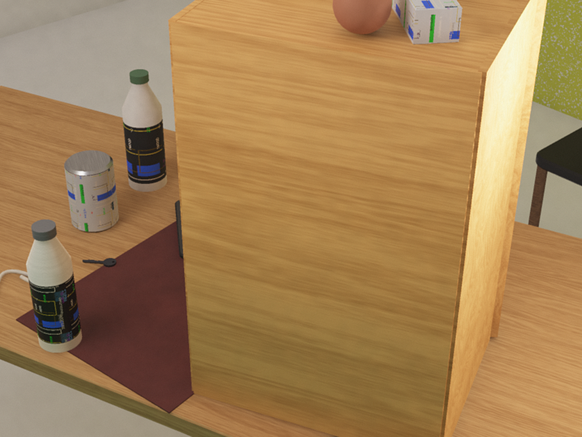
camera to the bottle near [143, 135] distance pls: 1632mm.
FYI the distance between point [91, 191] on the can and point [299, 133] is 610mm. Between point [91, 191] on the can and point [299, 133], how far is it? 610mm.
